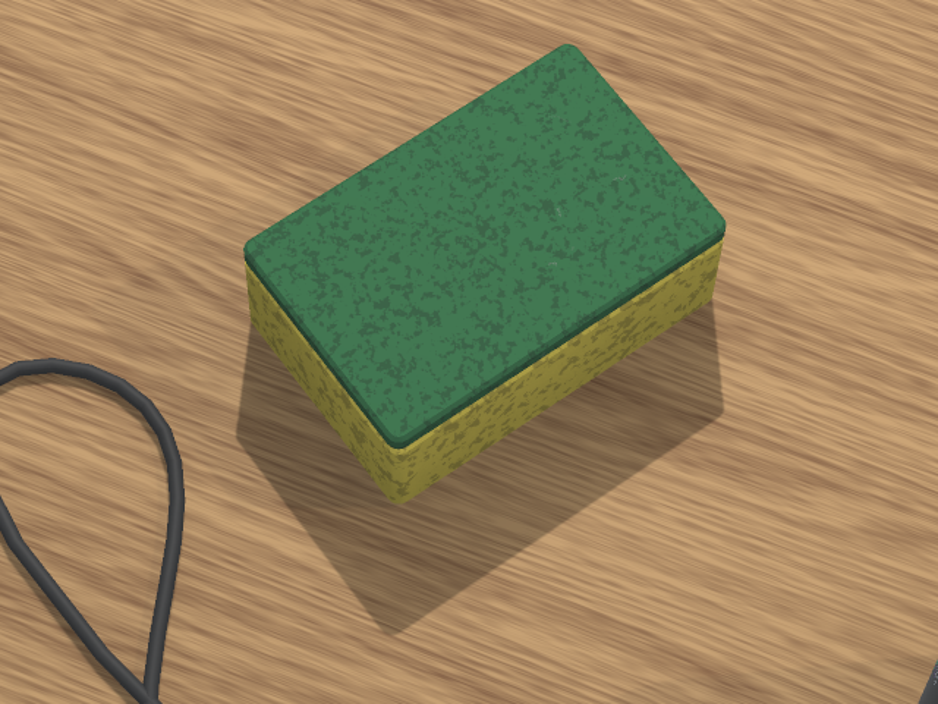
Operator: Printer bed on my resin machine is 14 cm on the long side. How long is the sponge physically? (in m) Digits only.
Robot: 0.108
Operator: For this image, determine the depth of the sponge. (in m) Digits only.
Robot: 0.761
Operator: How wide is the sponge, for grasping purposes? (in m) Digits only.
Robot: 0.075
